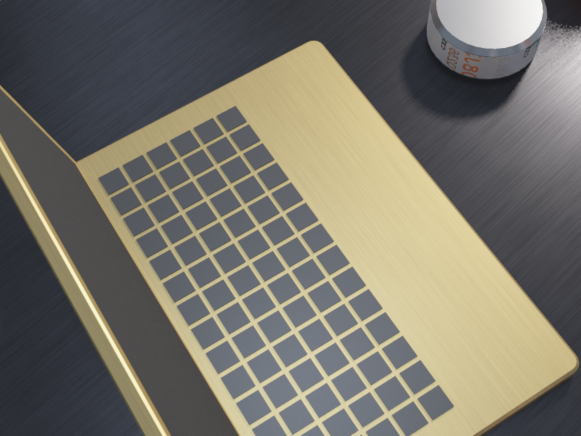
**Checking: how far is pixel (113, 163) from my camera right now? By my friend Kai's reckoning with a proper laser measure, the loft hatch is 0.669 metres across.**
0.647 metres

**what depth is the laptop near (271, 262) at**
0.606 metres

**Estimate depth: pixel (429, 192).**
0.628 metres

